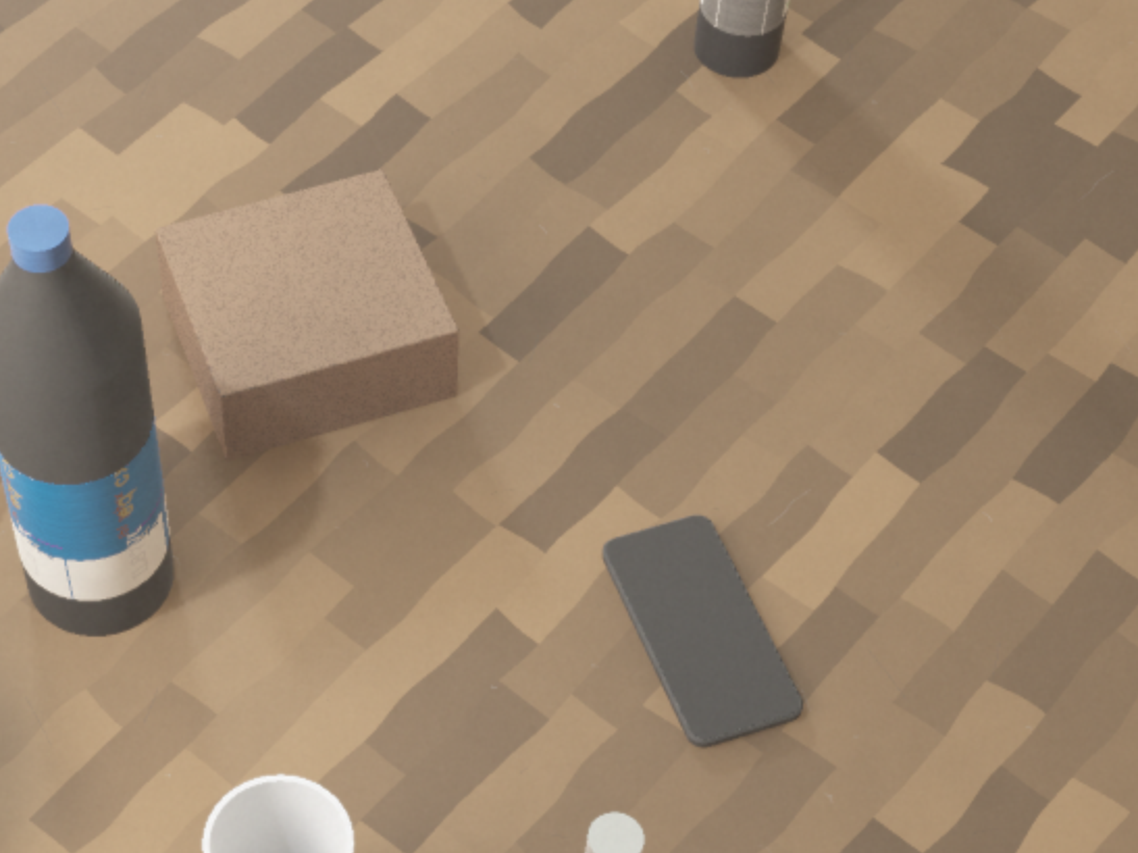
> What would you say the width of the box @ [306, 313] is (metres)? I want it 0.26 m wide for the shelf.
roughly 0.16 m
